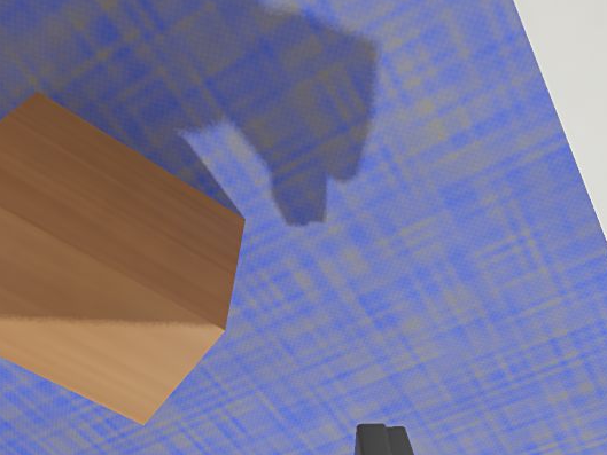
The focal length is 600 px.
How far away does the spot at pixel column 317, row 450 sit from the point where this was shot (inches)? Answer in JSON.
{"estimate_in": 10}

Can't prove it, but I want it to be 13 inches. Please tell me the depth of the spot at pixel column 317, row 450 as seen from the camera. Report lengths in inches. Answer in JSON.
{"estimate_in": 10}

